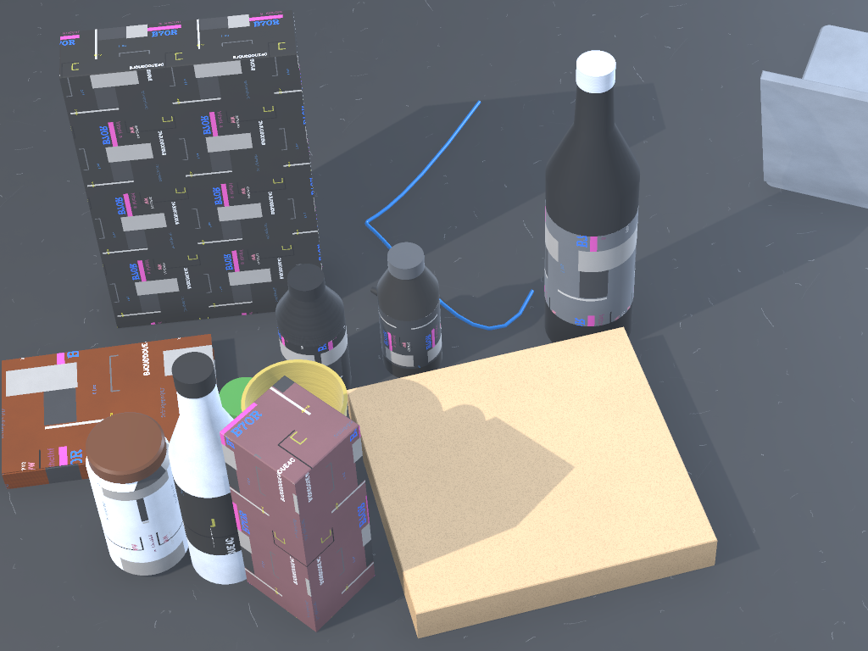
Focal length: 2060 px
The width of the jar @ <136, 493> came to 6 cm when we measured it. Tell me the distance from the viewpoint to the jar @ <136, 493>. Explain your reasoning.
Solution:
Actual size = 6.0 cm (from the question)
Opposite edges: (96, 501), (175, 486)
Size in the image = √((175 - 96)² + (501 - 486)²) = 80 px
Distance = focal length × actual size / size in the image = 2060 × 6.0 / 80 = 154.5 cm
